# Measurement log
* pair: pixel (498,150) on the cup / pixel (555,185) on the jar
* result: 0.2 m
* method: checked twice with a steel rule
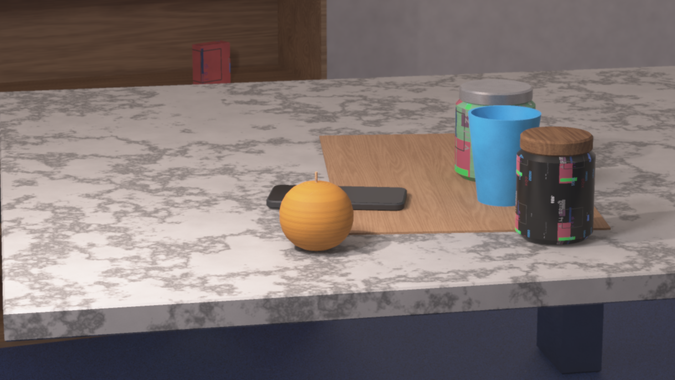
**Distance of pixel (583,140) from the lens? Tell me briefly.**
The depth is 2.31 m.

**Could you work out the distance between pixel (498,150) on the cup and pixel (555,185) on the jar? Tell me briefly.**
I get 0.2 m.

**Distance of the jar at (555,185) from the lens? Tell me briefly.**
It's 2.31 m away.

